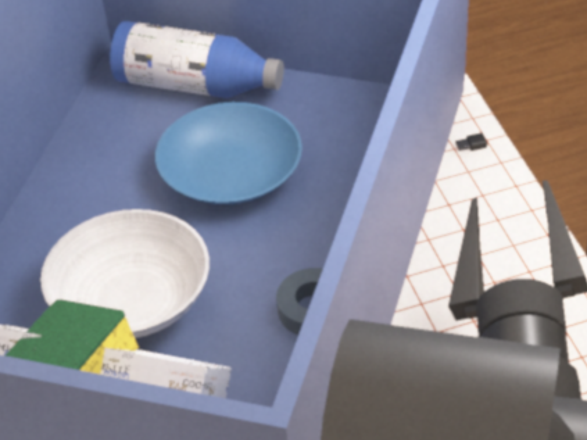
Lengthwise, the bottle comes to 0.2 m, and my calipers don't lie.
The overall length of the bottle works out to 0.2 m.
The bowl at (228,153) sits 1.4 m from the camera.
